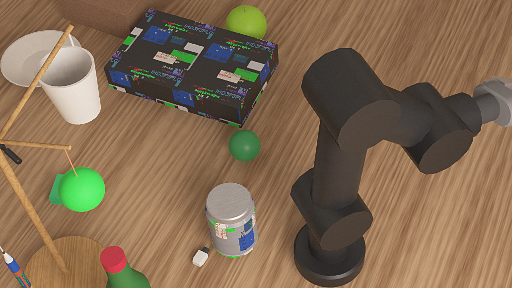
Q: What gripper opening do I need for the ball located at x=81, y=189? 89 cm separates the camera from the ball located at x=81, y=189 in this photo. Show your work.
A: Depth = 89.0 cm, as given
Opposite edges: (57, 189), (104, 189)
Apparent size = 104 - 57 = 47 px
Focal length ~ 720 px
Actual size = depth * apparent size / focal length = 89.0 * 47 / 720 = 5.8 cm
